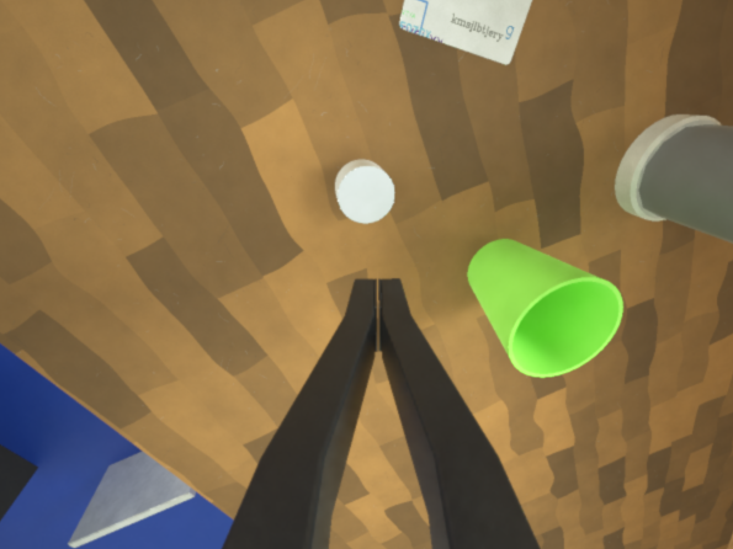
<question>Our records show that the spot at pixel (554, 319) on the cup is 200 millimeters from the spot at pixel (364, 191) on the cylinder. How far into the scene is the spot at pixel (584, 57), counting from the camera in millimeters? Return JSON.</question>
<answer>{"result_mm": 251}</answer>
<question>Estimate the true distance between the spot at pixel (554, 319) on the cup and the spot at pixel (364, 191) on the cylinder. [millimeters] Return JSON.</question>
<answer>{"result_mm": 200}</answer>
